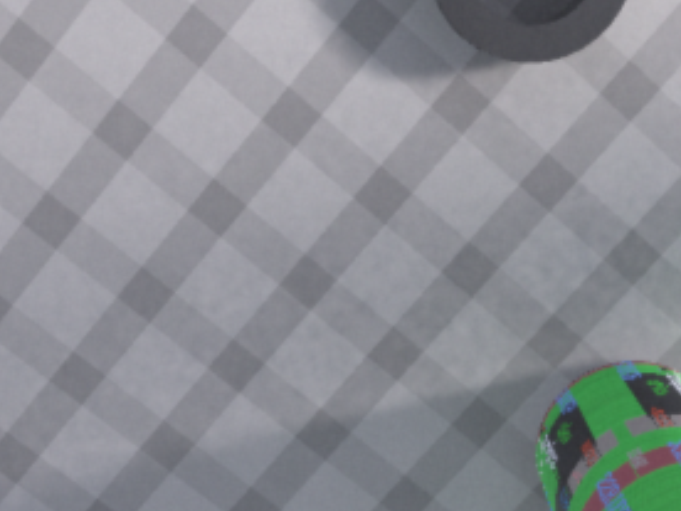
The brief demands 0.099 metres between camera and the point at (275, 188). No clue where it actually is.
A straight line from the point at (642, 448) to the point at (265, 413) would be 0.114 metres long.
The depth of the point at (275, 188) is 0.311 metres.
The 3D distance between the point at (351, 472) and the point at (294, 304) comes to 0.053 metres.
